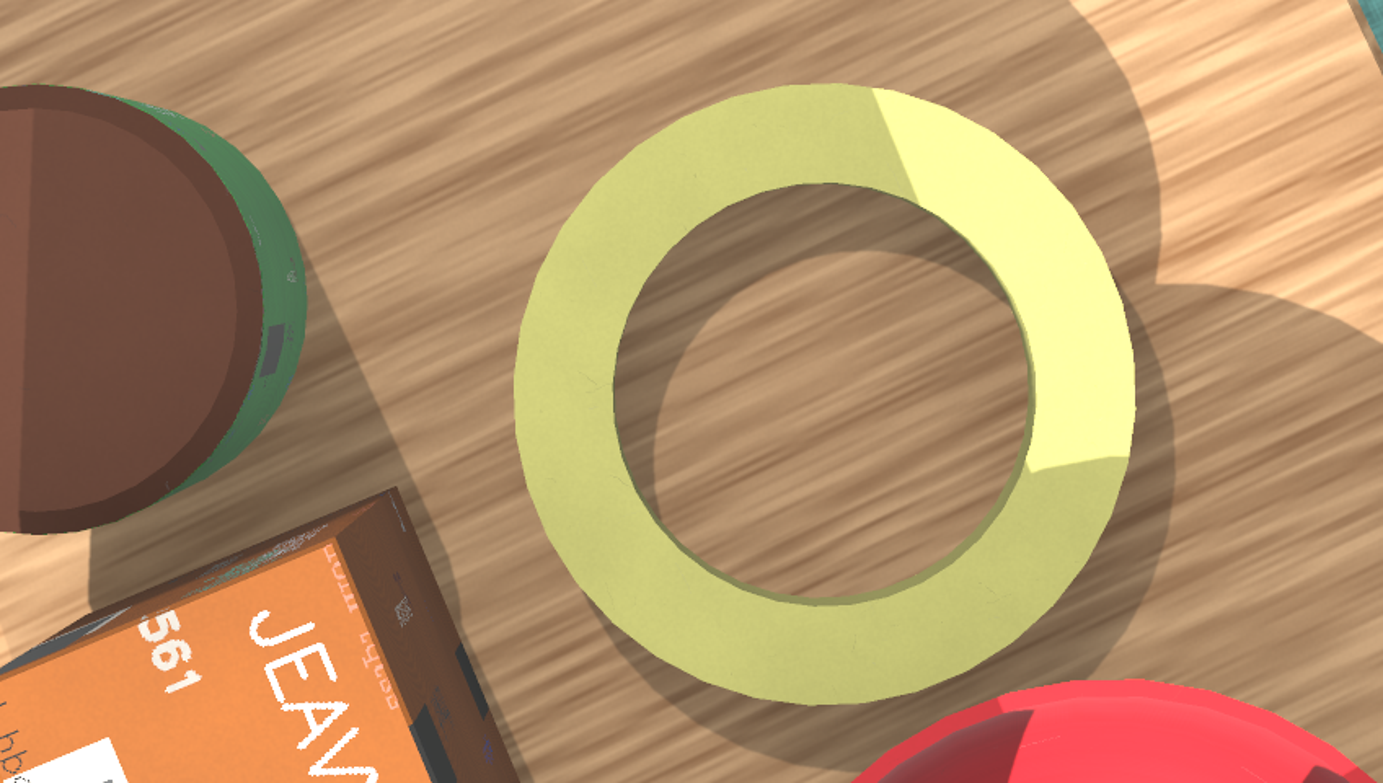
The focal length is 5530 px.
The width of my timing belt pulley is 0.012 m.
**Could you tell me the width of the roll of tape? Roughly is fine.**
about 0.11 m

